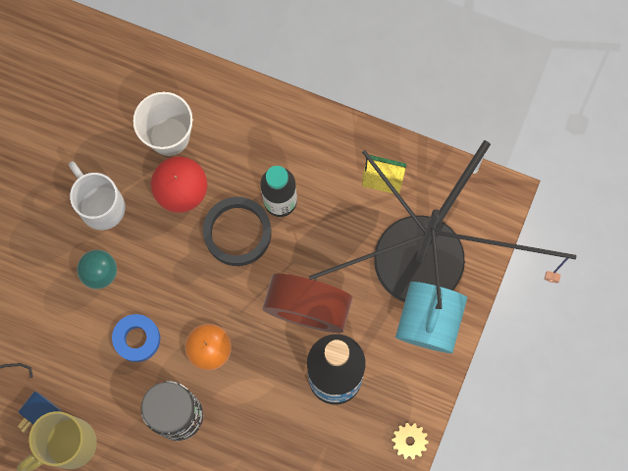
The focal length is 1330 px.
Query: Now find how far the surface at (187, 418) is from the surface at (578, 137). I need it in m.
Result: 1.45m or so.
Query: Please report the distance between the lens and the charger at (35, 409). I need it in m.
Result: The camera is 1.85m from the charger at (35, 409).
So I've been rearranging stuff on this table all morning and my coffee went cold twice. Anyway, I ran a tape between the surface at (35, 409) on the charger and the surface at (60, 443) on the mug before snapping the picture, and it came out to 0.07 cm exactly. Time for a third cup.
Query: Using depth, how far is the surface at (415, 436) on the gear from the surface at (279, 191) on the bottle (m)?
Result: Around 0.39m, point to point.
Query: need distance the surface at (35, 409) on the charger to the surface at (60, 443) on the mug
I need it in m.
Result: Roughly 0.07m. The 0.07 cm figure must have the wrong number or unit.
